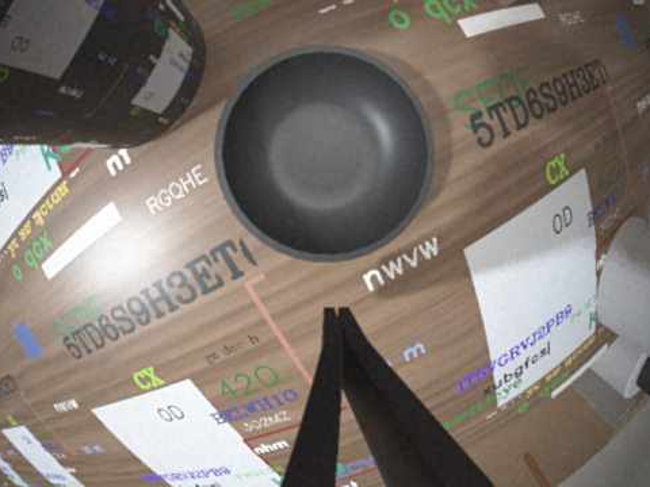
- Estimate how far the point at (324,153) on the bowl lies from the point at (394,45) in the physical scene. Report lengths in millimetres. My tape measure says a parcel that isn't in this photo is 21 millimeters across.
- About 61 millimeters
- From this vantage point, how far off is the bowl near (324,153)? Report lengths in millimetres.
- About 115 millimeters
